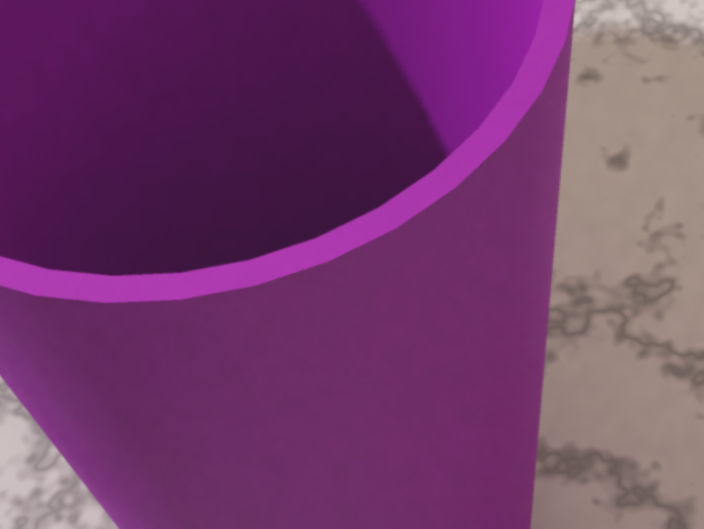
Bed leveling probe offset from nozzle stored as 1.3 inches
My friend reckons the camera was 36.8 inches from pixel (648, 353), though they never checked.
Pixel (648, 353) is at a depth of 10.8 inches.
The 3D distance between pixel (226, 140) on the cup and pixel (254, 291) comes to 3.4 inches.
